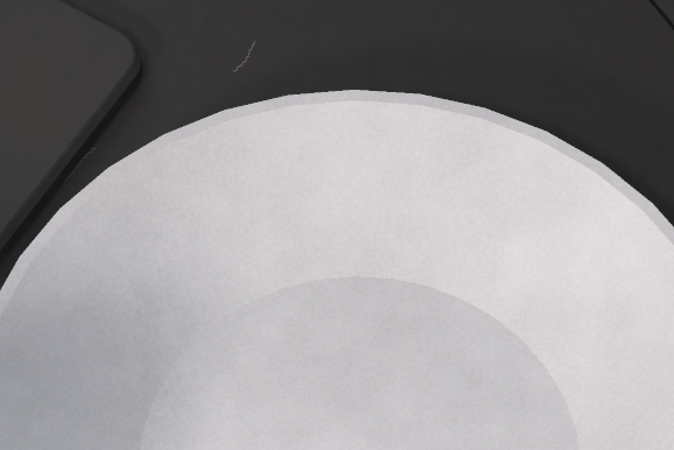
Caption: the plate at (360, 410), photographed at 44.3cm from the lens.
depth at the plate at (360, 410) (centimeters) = 44.3
